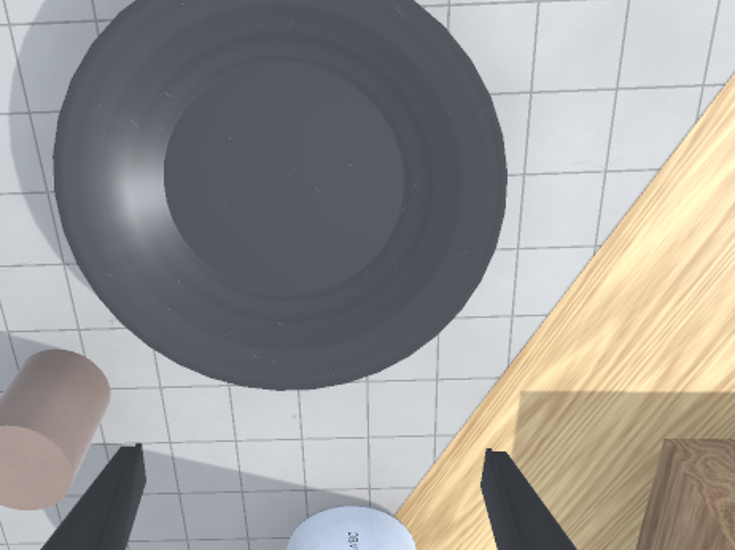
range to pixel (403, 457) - 0.355 m
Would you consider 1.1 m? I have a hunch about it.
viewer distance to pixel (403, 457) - 0.355 m
